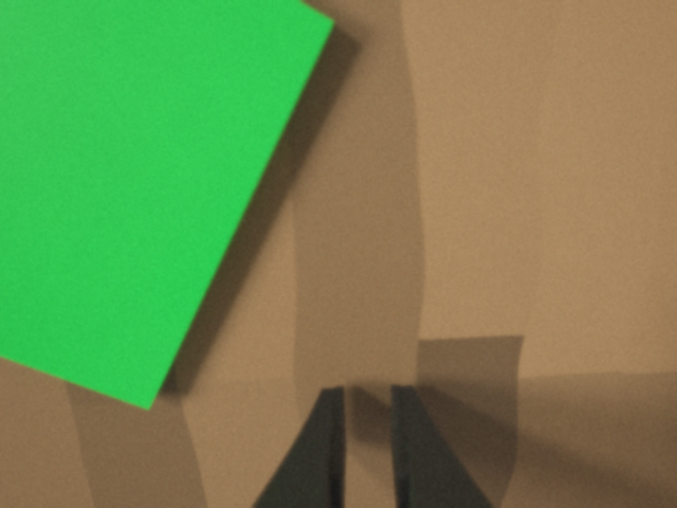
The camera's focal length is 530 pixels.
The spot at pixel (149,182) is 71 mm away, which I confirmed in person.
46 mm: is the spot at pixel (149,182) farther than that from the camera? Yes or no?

Yes.

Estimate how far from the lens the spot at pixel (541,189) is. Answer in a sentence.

Measured from the camera, the spot at pixel (541,189) is 76 mm away.

